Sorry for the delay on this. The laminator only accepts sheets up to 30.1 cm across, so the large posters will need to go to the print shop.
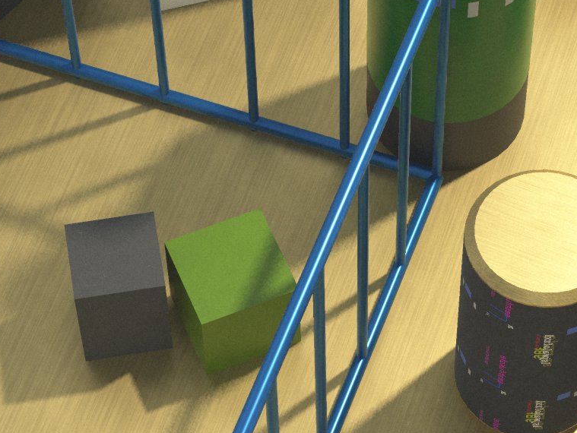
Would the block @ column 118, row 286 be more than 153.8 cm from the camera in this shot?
no
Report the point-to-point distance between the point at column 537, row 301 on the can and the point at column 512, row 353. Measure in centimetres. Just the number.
4.4
